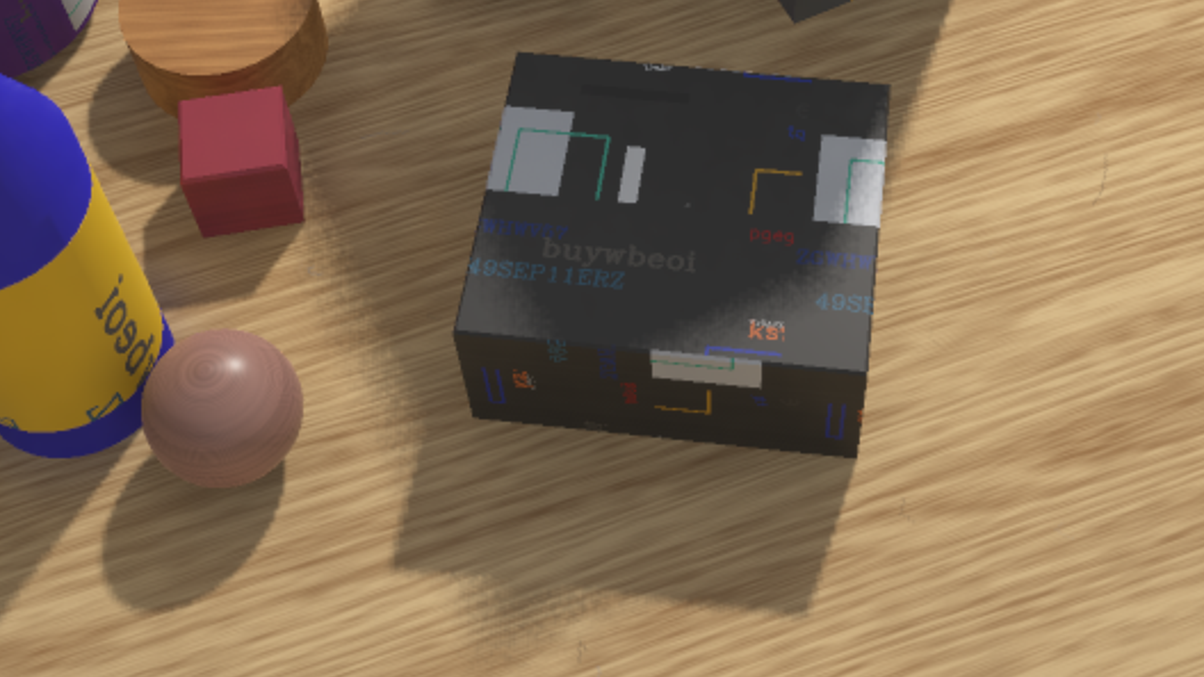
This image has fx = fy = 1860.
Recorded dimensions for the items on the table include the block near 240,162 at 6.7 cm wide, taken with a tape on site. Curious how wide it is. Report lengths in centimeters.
Measured across, the block near 240,162 comes to 6.7 cm.
